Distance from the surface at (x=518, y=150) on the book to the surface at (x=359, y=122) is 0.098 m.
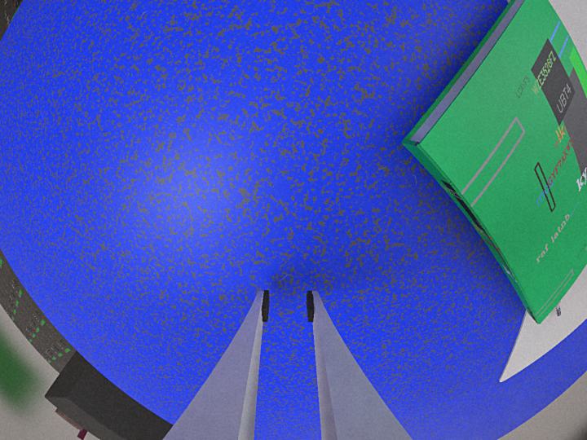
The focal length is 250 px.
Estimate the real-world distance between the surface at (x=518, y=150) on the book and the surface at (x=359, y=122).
Straight line: 0.098 m.

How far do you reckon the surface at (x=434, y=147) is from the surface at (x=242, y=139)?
It comes to 0.098 m.

